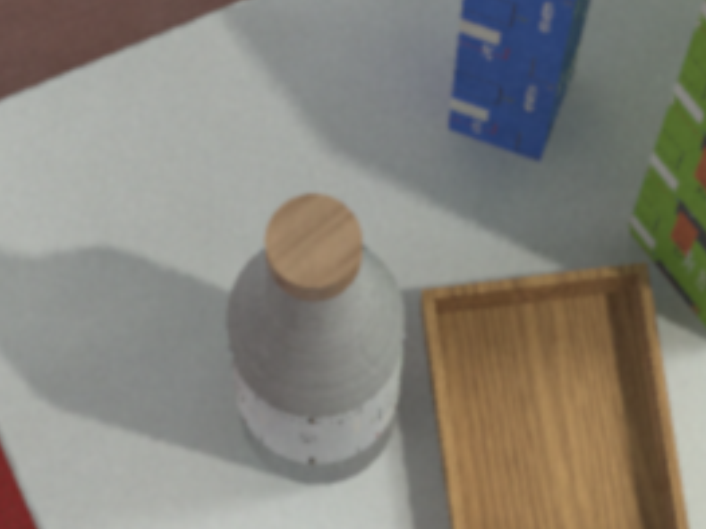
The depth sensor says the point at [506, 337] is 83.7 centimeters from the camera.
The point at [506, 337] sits 83.7 centimeters from the camera.
